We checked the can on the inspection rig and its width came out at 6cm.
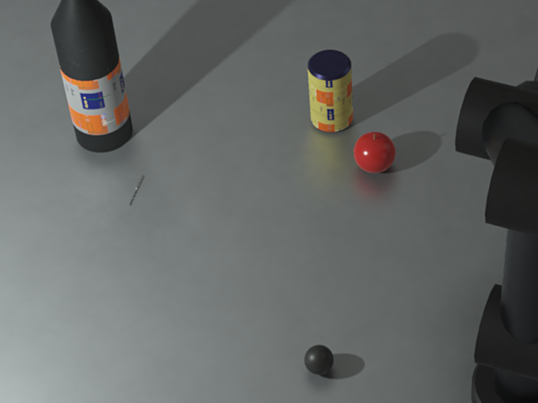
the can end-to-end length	12cm
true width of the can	6cm
